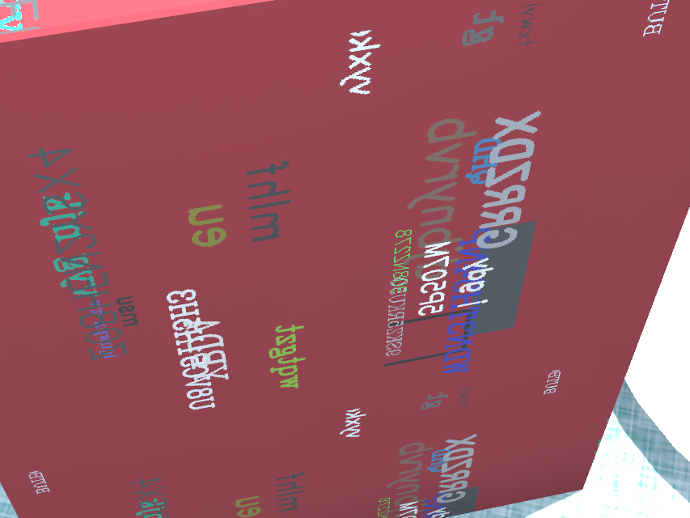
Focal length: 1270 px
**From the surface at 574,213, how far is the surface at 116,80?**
10 cm.

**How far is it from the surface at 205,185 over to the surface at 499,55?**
5.4 cm.

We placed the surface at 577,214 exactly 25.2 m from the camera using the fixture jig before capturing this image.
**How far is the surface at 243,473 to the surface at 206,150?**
12.5 cm.

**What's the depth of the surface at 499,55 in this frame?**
20.8 cm.

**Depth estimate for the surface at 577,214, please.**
Roughly 25.2 cm. The 25.2 m figure must have the wrong number or unit.

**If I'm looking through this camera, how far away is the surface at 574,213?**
25.1 cm.

